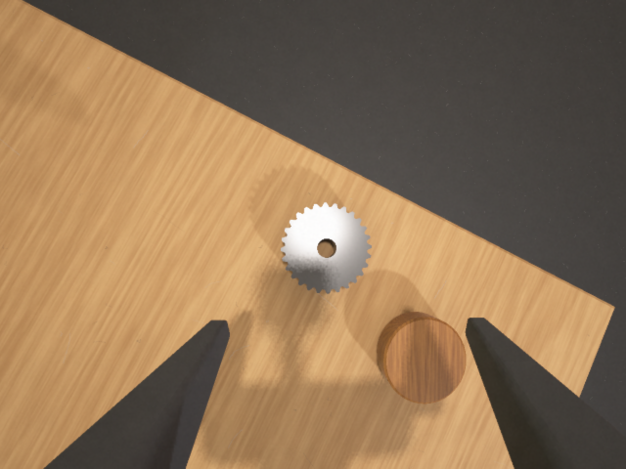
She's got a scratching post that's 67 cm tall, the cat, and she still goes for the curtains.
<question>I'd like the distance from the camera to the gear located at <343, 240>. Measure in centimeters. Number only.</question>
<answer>20</answer>
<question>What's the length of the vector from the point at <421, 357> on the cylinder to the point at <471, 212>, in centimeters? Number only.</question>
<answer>89</answer>
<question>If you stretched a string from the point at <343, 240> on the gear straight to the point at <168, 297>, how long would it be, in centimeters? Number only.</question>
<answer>11</answer>
